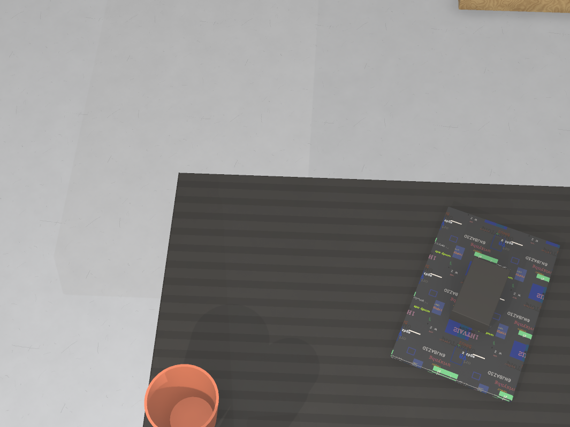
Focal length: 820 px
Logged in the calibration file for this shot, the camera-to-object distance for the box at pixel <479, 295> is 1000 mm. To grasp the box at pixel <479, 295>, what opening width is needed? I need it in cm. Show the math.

Distance from the camera ≈ 100.0 cm (as stated)
Edges: (461, 287), (498, 302)
Span in the image = √((498 − 461)² + (302 − 287)²) = 40 px
True span = distance from the camera × span in the image / focal length = 100.0 × 40 / 820 = 4.9 cm
